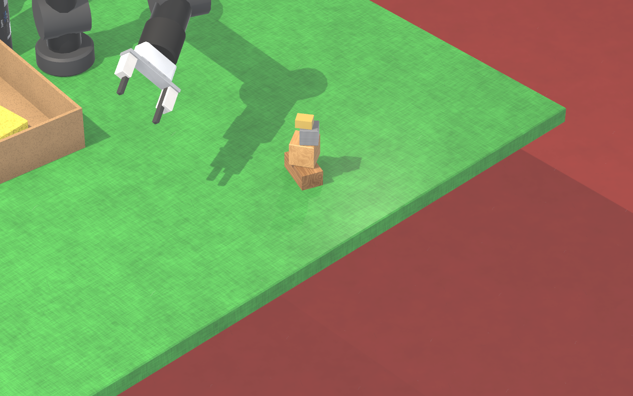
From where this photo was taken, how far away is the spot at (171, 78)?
3.02 m.

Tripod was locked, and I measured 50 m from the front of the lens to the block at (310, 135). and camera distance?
It looks closer to 3.08 m, so I'd double-check that 50 m.

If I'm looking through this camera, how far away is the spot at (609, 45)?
4.88 m.

